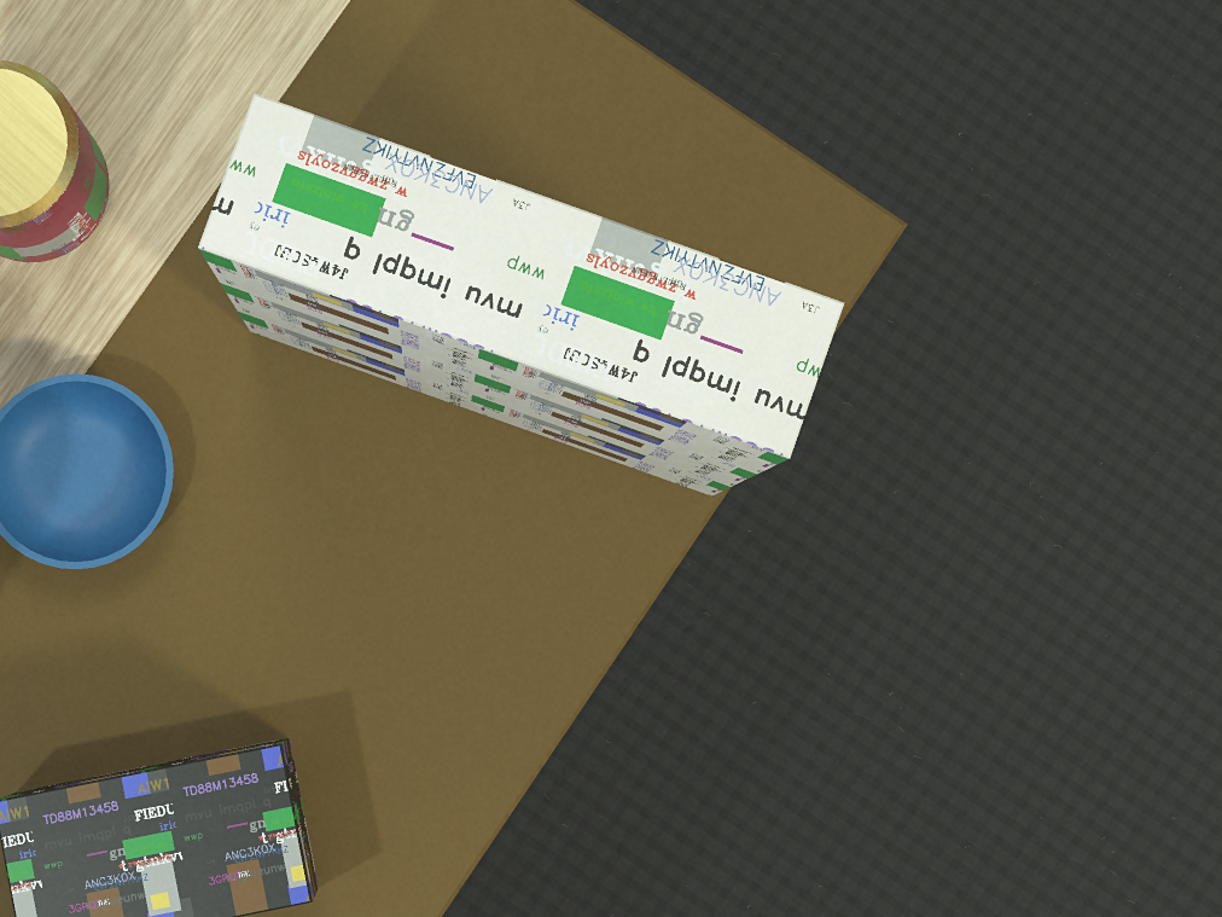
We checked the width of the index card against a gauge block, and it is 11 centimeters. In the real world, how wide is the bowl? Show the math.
Depth ≈ 130.7 cm
Endpoints: (6, 540), (144, 403)
Apparent size = √((144 - 6)² + (540 - 403)²) = 194 px
Focal length ≈ 3120 px
True size = depth × apparent size / focal length = 130.7 × 194 / 3120 = 8.1 cm
